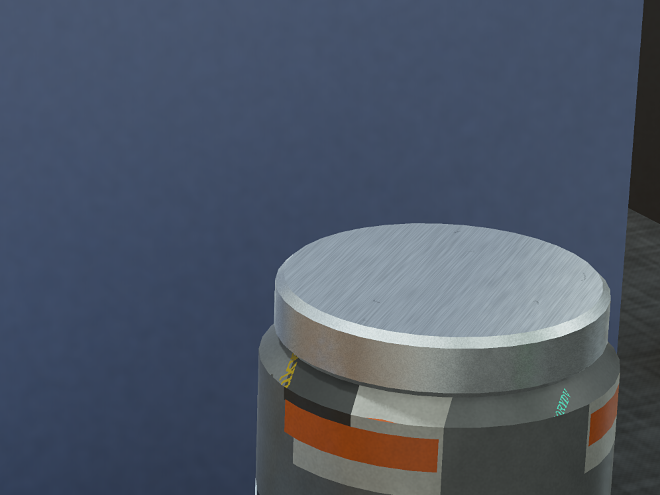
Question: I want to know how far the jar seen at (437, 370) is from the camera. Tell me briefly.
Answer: Close to 59.4 cm.

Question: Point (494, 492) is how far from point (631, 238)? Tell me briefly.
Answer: approx 51.3 cm

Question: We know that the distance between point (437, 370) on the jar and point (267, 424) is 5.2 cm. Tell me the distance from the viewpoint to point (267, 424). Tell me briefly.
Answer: Depth: 62.1 cm.

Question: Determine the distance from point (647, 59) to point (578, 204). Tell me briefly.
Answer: Straight line: 72.9 cm.

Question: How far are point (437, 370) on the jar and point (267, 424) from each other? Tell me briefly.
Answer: It's 5.2 cm, as stated.

